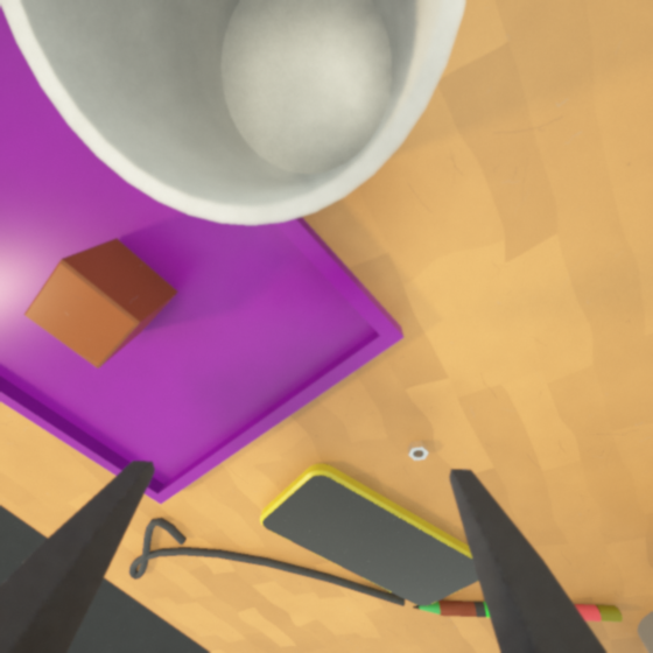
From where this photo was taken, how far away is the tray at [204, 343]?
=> Approximately 17.3 centimeters.
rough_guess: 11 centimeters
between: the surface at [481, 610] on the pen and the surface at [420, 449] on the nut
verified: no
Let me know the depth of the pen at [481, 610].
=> Approximately 26 centimeters.
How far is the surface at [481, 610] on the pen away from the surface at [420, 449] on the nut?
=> Approximately 17.6 centimeters.
